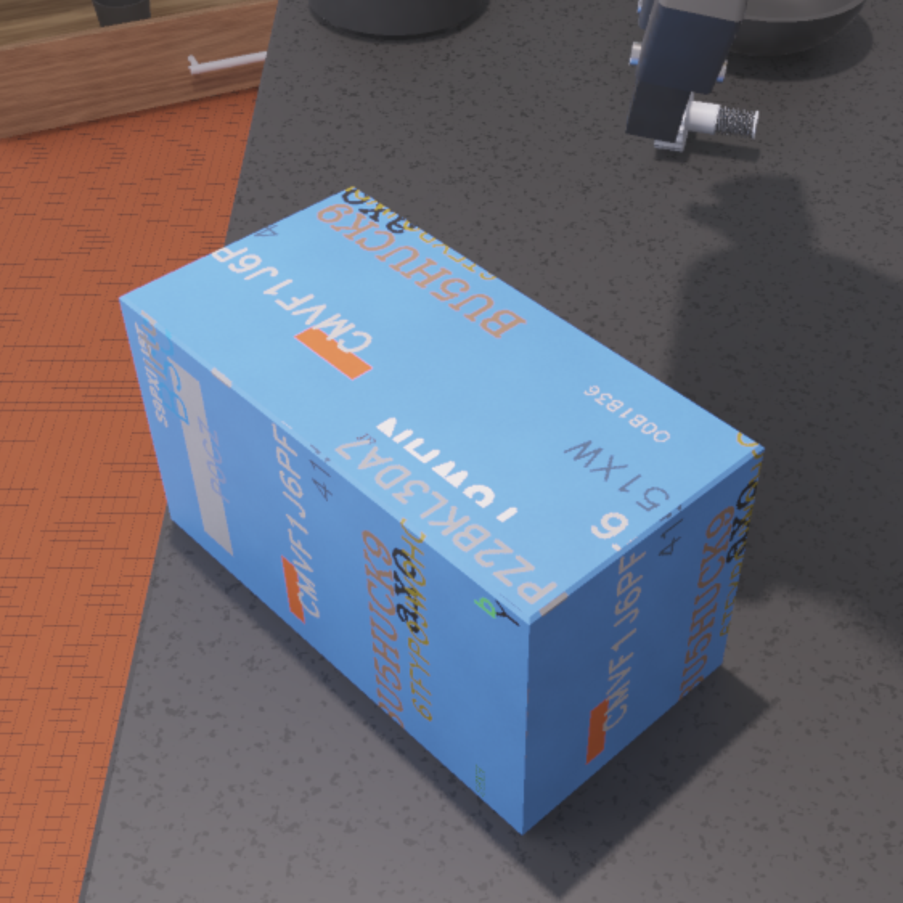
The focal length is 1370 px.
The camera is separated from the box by 0.254 metres.
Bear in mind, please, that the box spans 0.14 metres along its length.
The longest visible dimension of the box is 0.14 metres.
